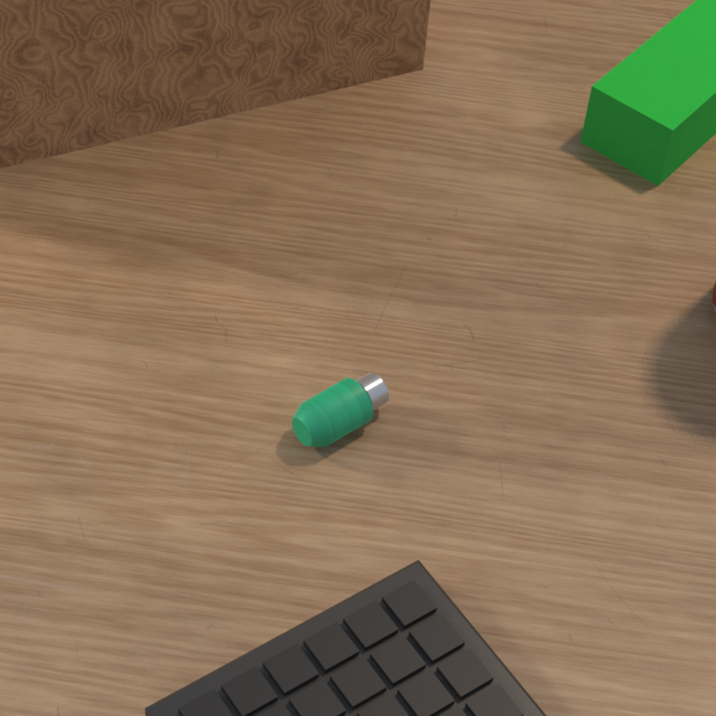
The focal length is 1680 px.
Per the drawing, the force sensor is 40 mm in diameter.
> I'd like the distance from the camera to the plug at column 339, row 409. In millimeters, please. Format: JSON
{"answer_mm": 738}
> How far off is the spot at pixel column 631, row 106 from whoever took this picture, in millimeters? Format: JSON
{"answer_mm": 858}
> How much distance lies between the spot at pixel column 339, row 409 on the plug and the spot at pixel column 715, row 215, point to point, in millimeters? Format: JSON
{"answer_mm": 250}
